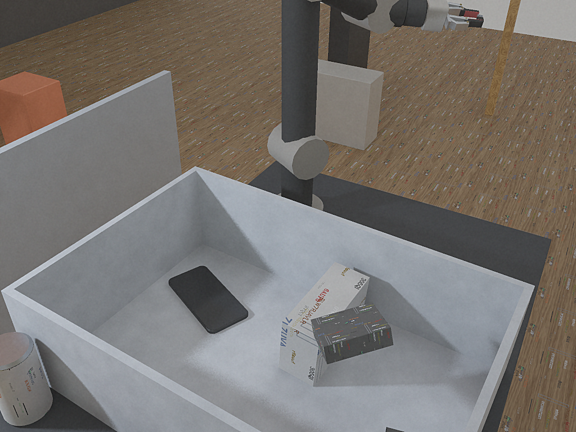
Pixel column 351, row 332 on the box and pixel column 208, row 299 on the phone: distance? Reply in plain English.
The segment joining pixel column 351, row 332 on the box and pixel column 208, row 299 on the phone has a length of 33.3 cm.

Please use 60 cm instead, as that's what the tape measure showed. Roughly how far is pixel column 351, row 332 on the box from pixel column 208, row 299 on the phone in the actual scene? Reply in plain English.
Pixel column 351, row 332 on the box and pixel column 208, row 299 on the phone are 60 cm apart.

